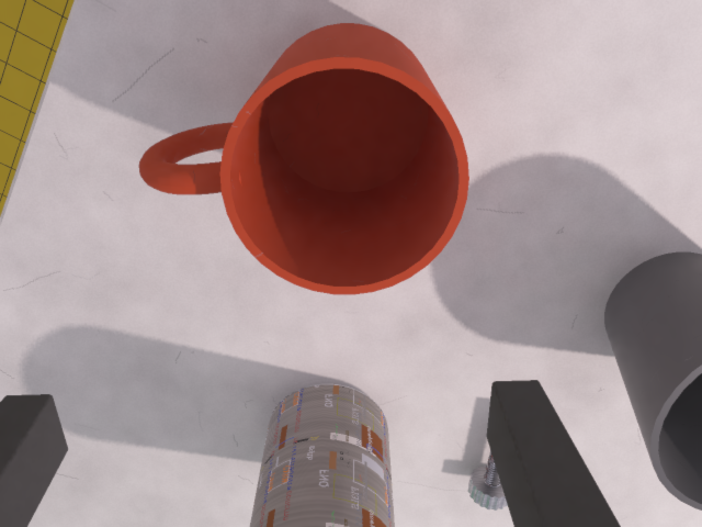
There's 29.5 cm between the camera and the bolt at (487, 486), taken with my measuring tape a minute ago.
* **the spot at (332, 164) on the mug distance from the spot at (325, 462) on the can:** 11.4 cm.
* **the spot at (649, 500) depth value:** 31.7 cm.
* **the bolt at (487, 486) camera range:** 29.5 cm.
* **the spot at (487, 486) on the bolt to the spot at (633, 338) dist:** 10.8 cm.
